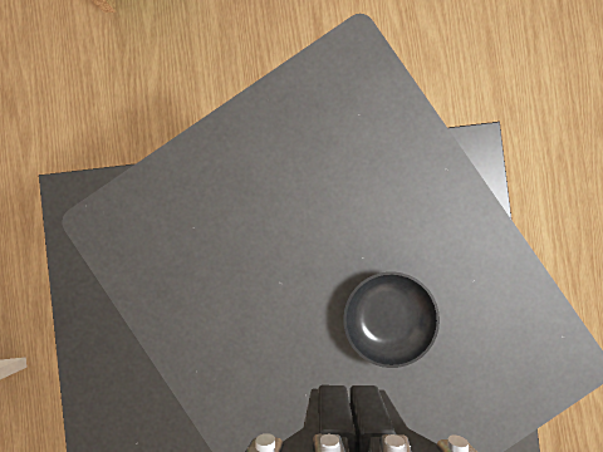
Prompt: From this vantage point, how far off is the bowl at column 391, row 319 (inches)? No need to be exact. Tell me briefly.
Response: The distance between the lens and the bowl at column 391, row 319 is 15 in.

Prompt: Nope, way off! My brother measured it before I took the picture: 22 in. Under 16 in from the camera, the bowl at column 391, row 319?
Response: No

